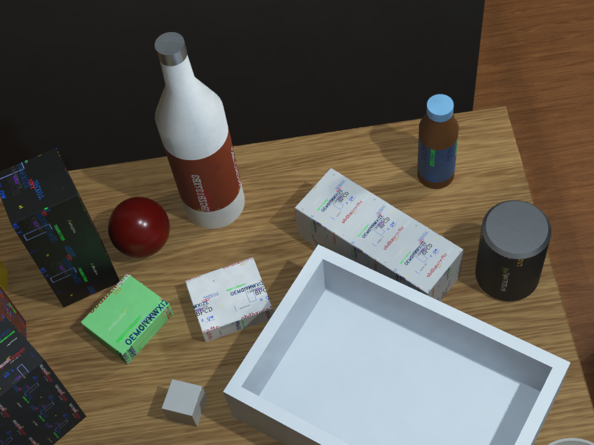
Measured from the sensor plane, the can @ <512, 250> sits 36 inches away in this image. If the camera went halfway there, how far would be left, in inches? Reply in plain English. That comes to 18 inches.
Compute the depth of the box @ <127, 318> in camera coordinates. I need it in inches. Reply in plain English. Depth: 38.9 inches.
